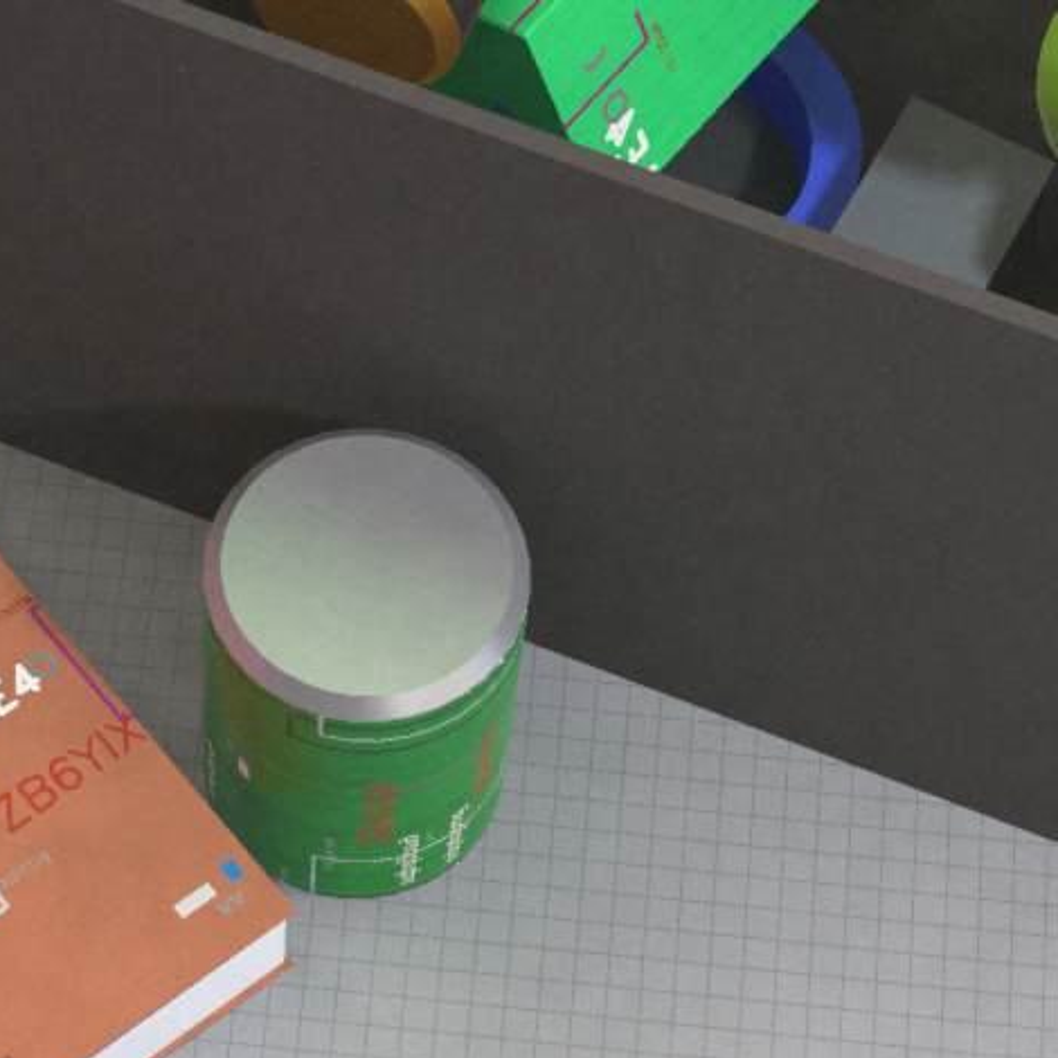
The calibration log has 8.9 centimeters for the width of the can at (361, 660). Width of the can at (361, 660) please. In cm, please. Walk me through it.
Real size = 8.9 cm (your figure)
There's nothing to calculate: the width is 8.9 cm.
